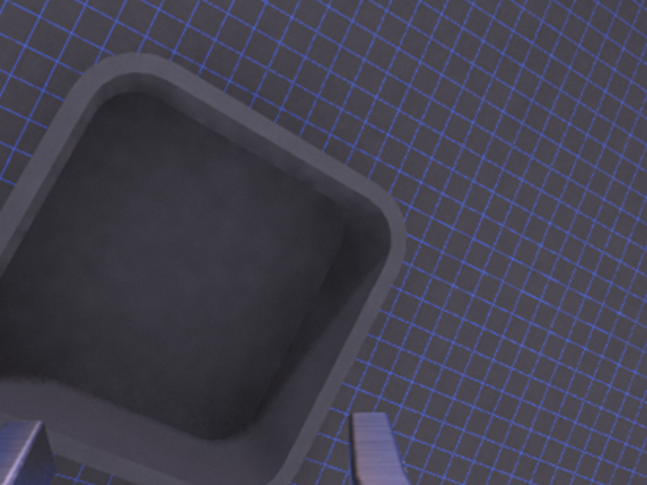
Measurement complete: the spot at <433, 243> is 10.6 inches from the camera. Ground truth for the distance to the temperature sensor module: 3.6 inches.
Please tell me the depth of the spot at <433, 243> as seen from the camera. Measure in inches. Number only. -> 10.6
